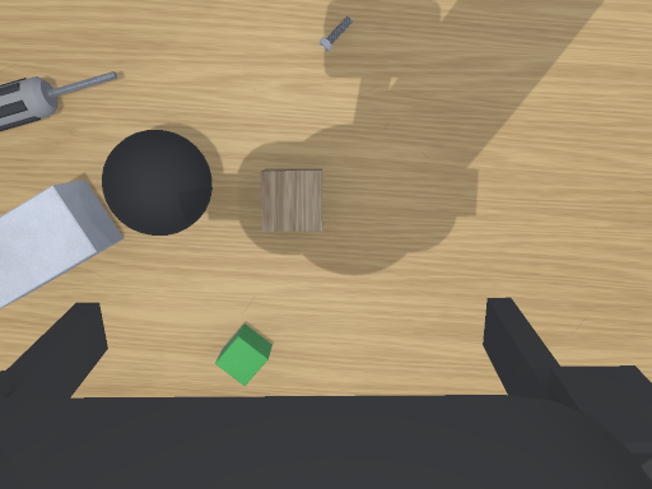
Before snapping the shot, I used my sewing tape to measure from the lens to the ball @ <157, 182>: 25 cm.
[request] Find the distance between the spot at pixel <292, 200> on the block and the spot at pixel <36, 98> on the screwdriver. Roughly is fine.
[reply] 15 cm
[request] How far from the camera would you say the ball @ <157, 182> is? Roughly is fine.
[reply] 25 cm
